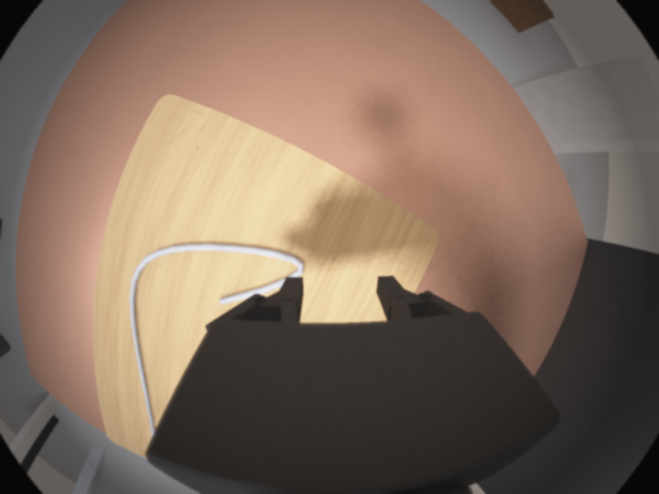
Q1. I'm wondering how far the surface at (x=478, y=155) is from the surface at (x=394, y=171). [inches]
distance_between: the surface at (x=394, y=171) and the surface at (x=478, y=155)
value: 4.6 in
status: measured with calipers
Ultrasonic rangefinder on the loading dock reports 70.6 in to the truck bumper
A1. 4.6 in

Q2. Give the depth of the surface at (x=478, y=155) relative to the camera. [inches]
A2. 8.2 in

